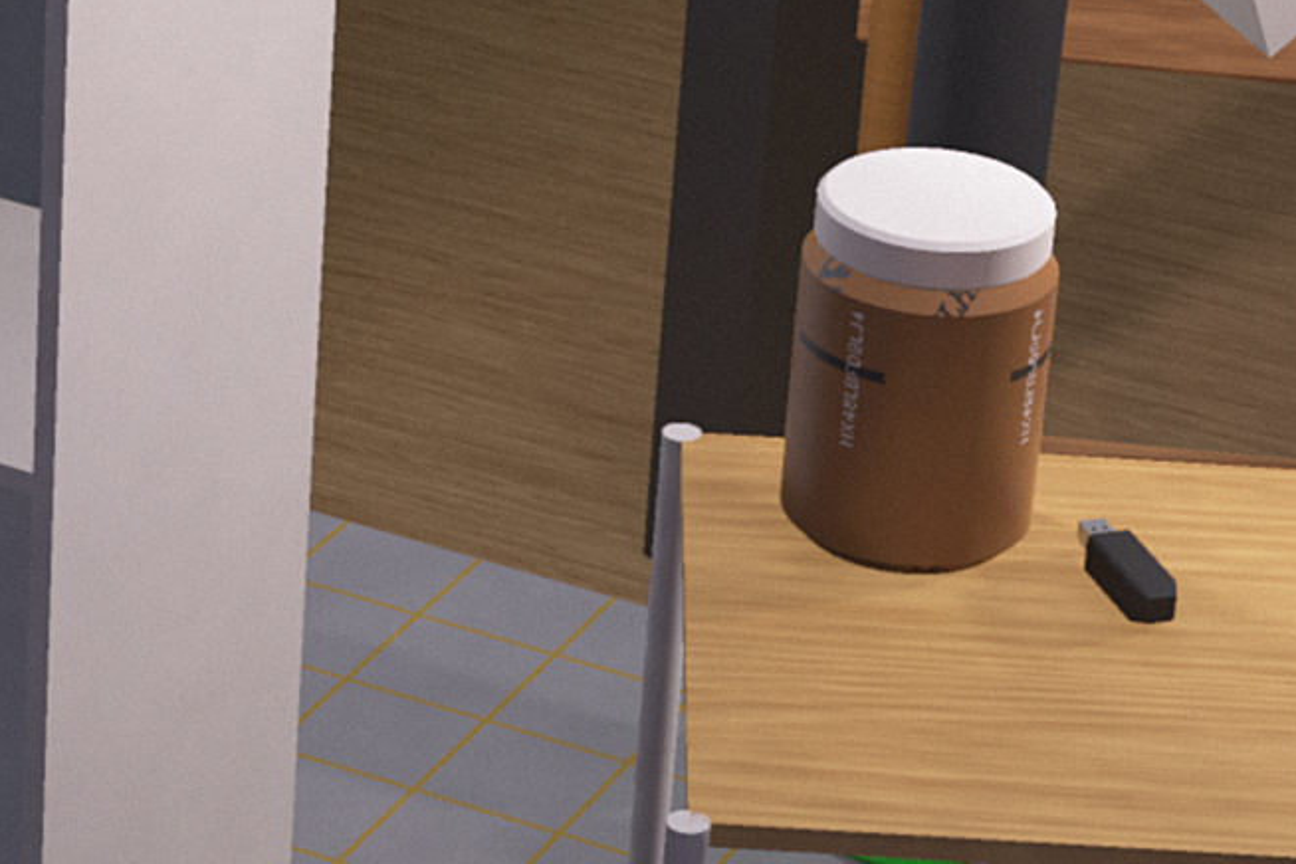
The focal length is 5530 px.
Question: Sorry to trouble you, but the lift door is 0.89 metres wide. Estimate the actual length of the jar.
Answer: 0.12 metres.

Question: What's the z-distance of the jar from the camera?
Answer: 1.51 metres.

